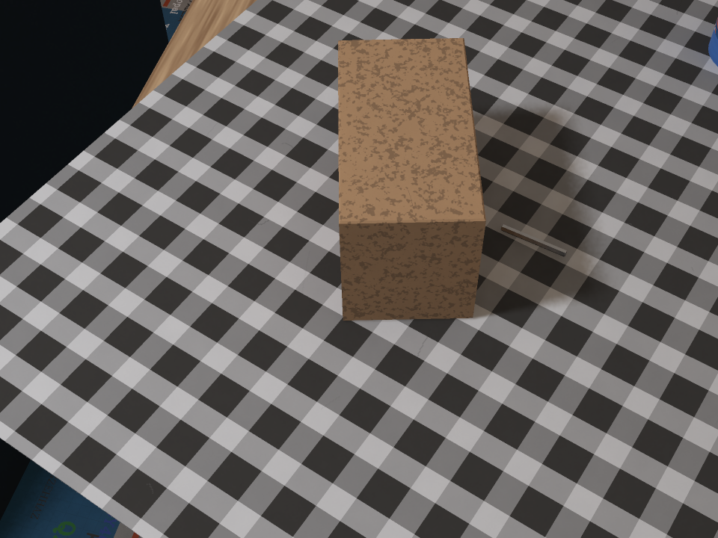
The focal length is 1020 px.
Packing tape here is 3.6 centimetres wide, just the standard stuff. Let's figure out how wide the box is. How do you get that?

Distance ≈ 45.5 cm
Edge pixels: (338, 180), (480, 177)
Apparent size = √((480 − 338)² + (180 − 177)²) = 142 px
True size = distance × apparent size ÷ focal length = 45.5 × 142 ÷ 1020 = 6.3 cm
